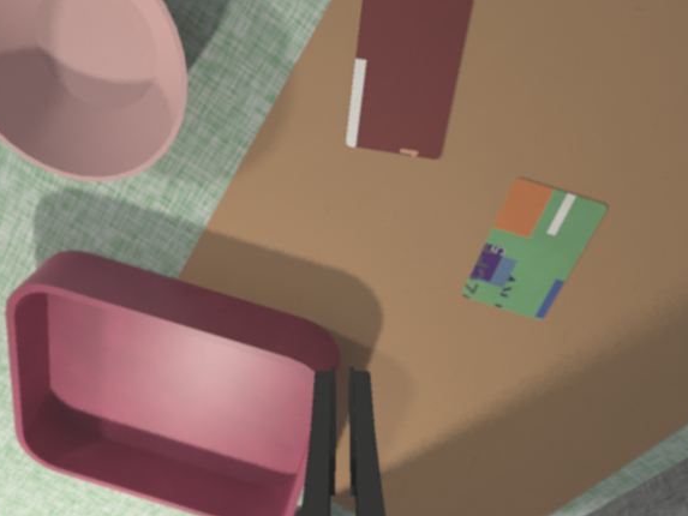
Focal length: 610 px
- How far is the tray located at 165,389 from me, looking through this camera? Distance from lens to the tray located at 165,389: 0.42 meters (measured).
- 0.42 meters
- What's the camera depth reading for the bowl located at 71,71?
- 0.31 meters
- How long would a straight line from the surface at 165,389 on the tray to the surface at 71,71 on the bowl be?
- 0.217 meters
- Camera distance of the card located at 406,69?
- 0.285 meters
